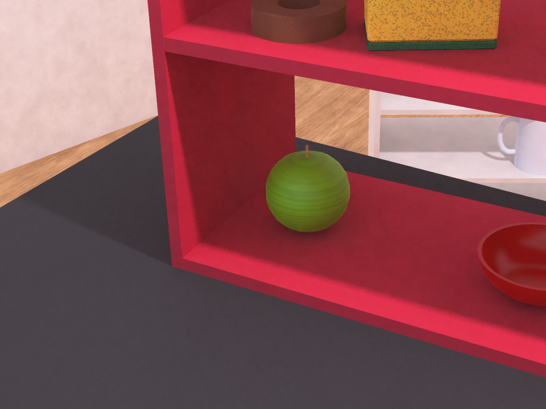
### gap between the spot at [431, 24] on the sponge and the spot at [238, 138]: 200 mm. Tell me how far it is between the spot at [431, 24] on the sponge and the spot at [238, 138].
200 mm.

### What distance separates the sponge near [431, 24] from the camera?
581 mm.

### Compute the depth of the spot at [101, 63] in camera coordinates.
2459 mm.

